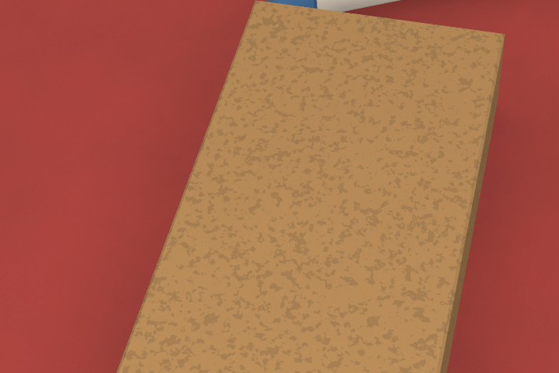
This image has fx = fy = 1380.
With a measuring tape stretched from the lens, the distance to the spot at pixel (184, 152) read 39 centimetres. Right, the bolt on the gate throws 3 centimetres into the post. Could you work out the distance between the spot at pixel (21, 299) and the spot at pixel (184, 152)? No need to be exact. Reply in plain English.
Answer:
6 centimetres
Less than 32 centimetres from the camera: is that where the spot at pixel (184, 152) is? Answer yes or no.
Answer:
no
